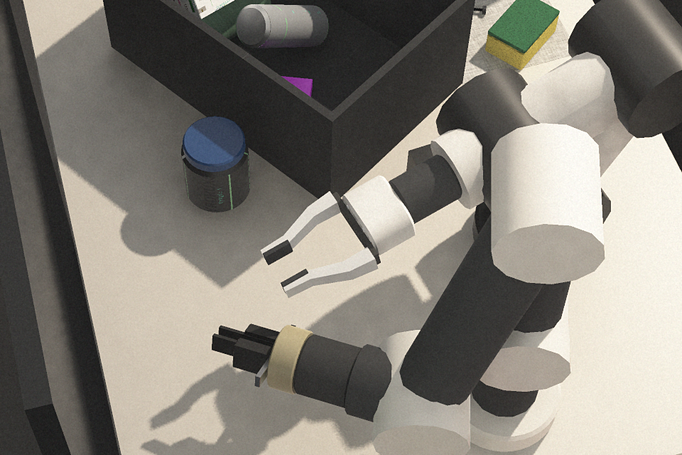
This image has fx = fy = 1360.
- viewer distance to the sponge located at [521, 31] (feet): 5.7
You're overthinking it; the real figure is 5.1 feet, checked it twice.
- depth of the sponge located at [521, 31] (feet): 5.1
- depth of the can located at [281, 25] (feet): 4.8
